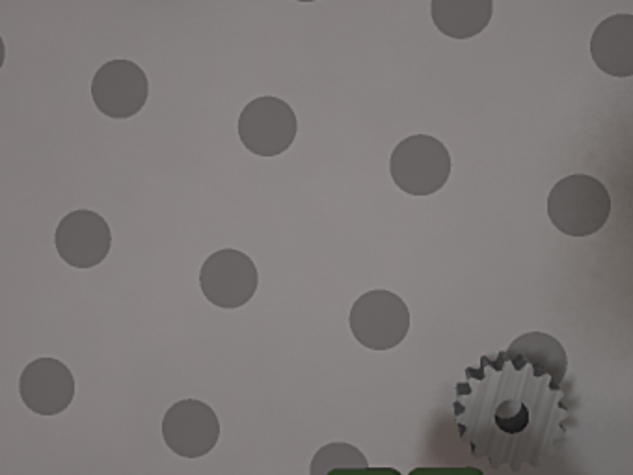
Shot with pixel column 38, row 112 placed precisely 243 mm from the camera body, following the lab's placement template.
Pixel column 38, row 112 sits 243 mm from the camera.
